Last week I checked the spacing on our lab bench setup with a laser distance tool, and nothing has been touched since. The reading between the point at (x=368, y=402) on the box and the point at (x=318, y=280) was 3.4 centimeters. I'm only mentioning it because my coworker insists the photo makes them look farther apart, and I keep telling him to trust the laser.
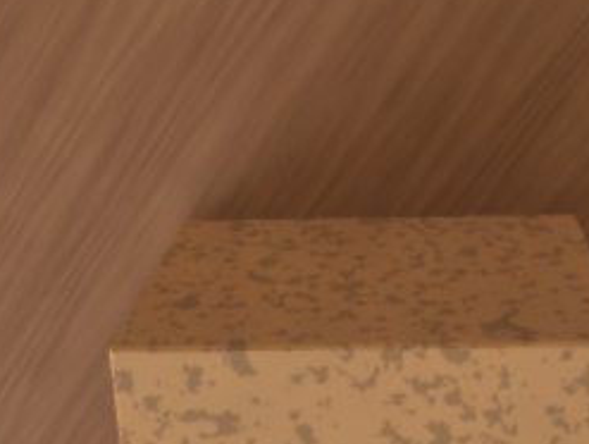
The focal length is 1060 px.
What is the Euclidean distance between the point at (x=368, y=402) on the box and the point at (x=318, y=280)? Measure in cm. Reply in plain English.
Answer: The Euclidean distance from the point at (x=368, y=402) on the box to the point at (x=318, y=280) measures 3.4 centimeters.
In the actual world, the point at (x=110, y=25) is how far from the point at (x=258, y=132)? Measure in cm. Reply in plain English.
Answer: The direct distance between the point at (x=110, y=25) and the point at (x=258, y=132) works out to 4.1 centimeters.
